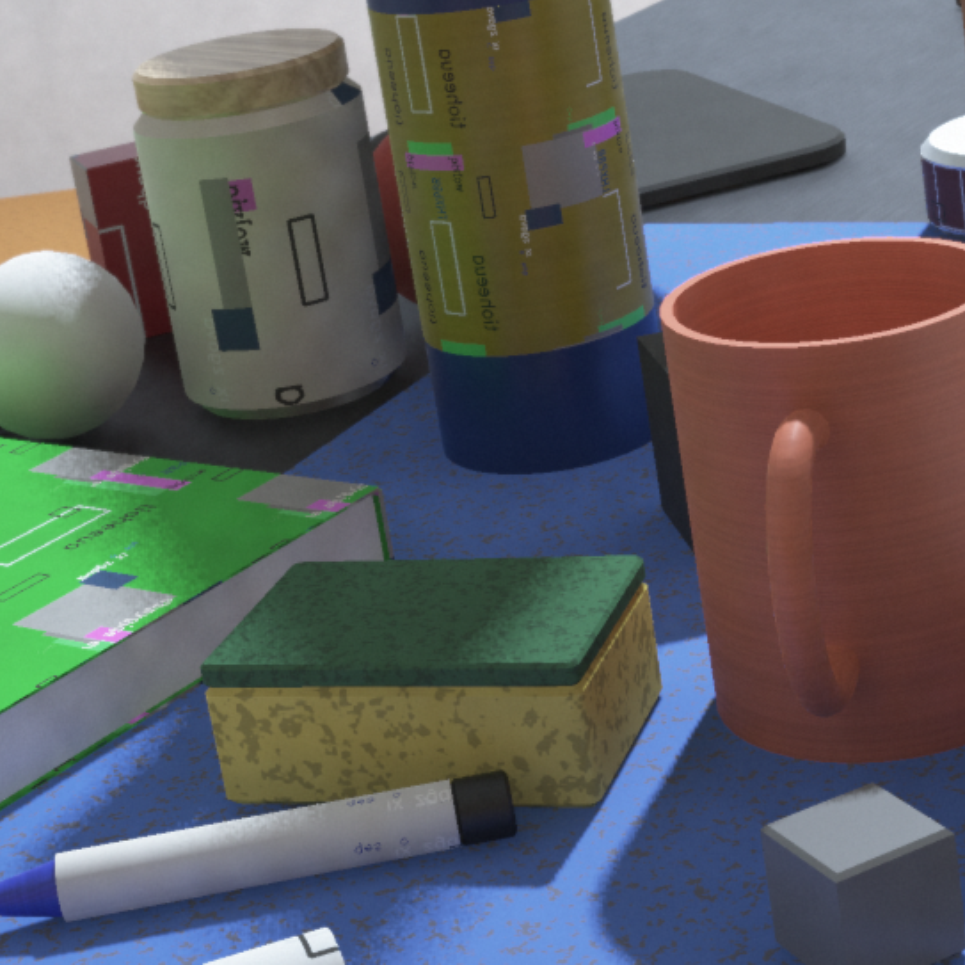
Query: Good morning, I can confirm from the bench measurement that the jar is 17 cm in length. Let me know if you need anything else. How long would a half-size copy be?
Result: That would be 8.5 cm.
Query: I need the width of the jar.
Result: 10 cm wide.
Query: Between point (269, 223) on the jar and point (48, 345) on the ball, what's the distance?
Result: I get 10.9 cm.
